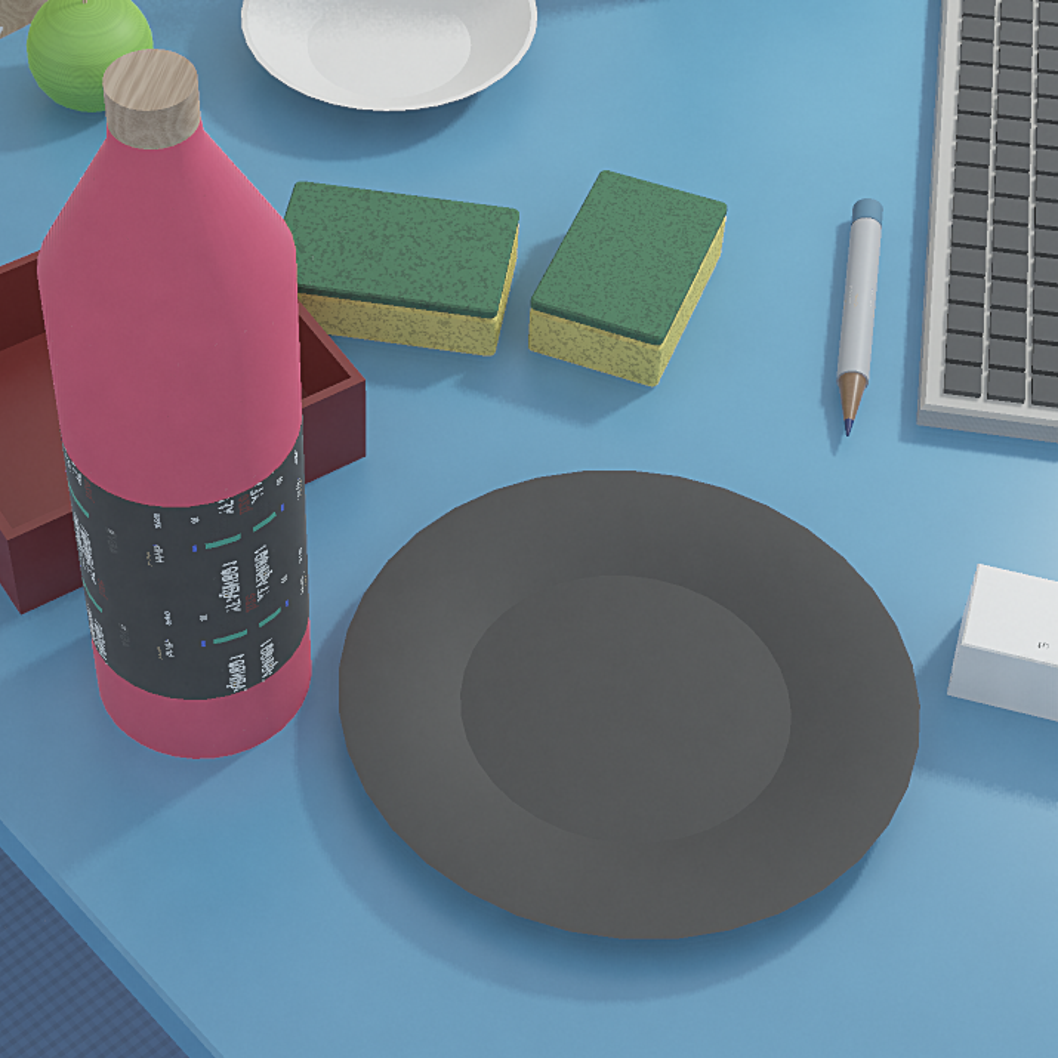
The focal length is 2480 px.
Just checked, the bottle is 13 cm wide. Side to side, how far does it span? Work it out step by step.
Actual size ≈ 13.0 cm (as stated)
There's nothing to calculate: the width is 13.0 cm.
